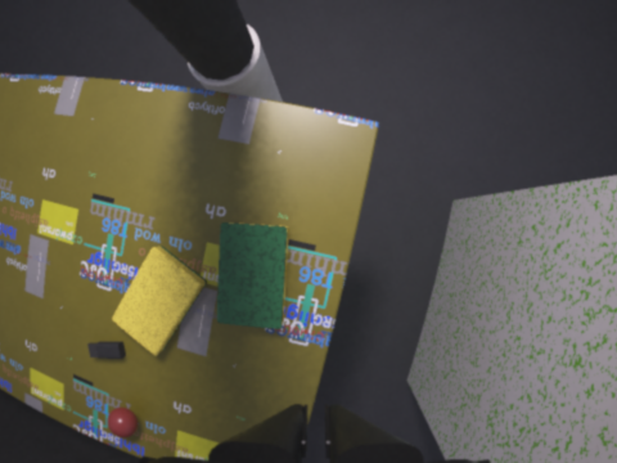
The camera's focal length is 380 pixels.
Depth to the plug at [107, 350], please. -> 43.4 cm.
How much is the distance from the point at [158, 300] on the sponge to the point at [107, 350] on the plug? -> 11.4 cm.
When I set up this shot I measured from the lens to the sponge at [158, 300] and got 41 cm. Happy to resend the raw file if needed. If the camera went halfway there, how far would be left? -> 20.5 cm.
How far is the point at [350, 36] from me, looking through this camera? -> 100.2 cm.
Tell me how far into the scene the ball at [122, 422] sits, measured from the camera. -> 40.6 cm.
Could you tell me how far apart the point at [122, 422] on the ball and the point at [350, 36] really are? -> 105.8 cm.
